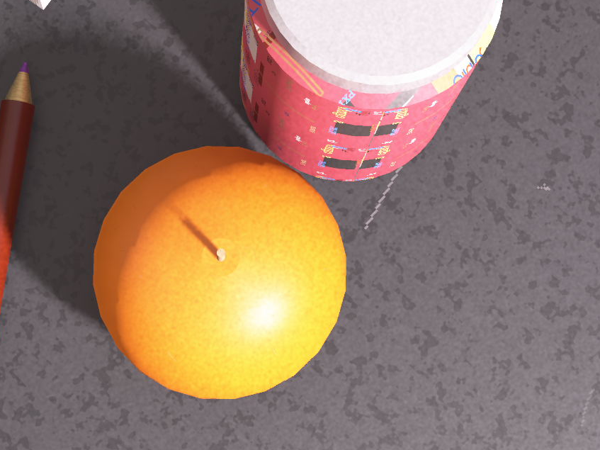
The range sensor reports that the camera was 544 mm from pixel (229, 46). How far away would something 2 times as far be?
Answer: 1088 mm
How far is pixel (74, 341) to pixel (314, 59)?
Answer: 140 mm
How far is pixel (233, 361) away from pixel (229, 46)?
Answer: 105 mm
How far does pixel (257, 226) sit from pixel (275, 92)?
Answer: 34 mm
